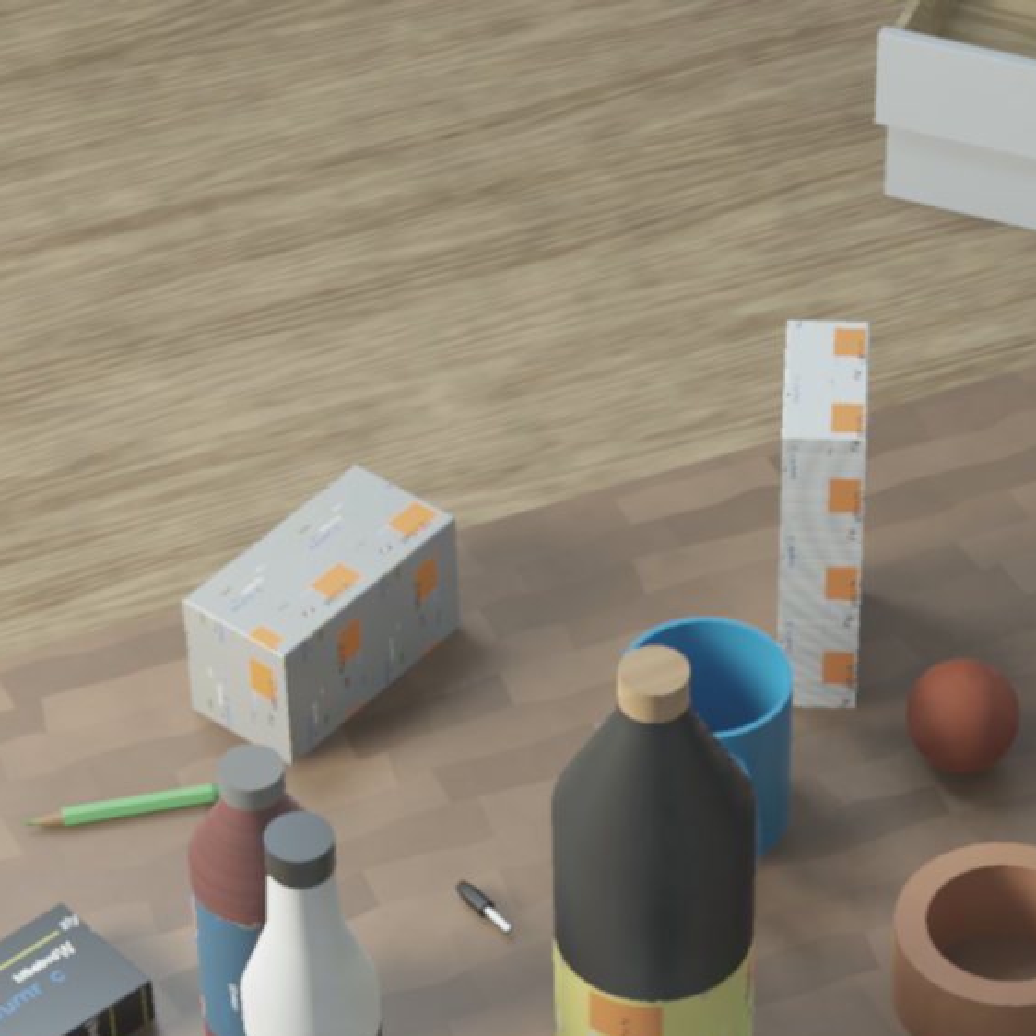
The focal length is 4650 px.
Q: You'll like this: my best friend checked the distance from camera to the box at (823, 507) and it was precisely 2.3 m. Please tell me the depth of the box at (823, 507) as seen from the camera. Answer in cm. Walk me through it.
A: Distance ≈ 230.0 cm (from the question)
No estimate is needed, so the answer is 230.0 cm.
